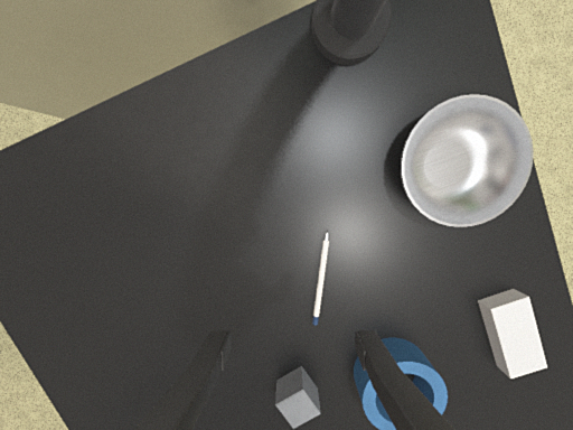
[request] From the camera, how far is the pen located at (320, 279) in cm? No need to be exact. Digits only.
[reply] 35
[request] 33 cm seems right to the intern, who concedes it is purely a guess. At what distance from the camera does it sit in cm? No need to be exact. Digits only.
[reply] 35
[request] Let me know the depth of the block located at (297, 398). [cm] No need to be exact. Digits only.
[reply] 33
